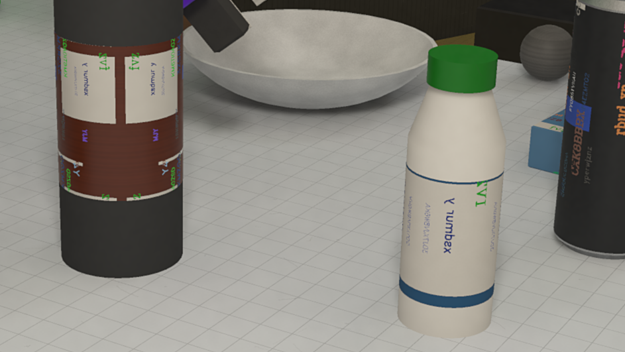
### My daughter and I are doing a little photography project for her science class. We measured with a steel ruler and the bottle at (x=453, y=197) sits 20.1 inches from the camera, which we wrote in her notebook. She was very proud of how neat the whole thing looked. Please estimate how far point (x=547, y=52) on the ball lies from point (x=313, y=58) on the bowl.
I get 5.5 inches.

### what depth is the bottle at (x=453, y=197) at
That's given as 20.1 inches.

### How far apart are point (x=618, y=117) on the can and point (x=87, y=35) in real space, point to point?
8.5 inches

